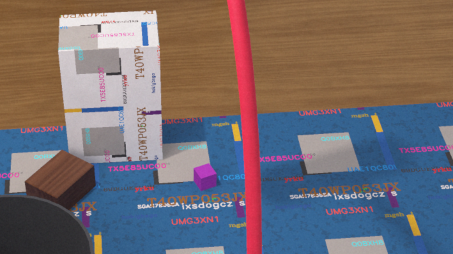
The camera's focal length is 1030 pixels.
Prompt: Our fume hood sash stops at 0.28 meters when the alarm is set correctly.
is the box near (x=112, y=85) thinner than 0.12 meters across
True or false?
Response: true

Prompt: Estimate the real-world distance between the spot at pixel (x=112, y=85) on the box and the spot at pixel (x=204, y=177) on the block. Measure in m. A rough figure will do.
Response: 0.14

